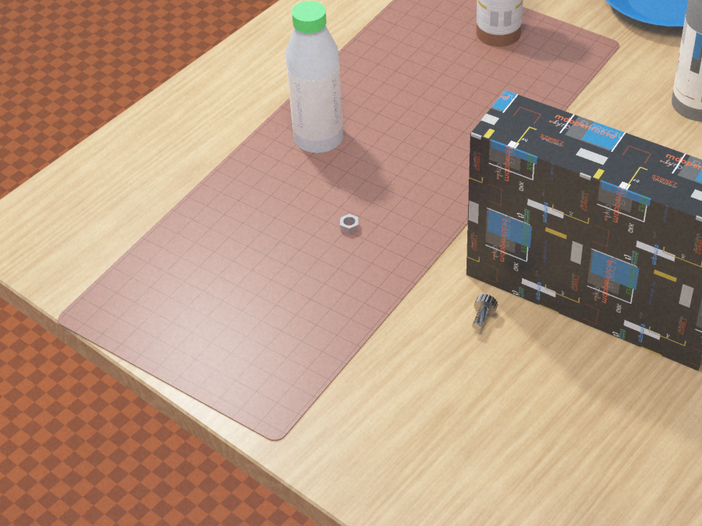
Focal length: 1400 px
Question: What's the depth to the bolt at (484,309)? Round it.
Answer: Looks like 117 cm.

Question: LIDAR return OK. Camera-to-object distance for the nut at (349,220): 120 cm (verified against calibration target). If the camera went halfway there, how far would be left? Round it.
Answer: That comes to 60 cm.

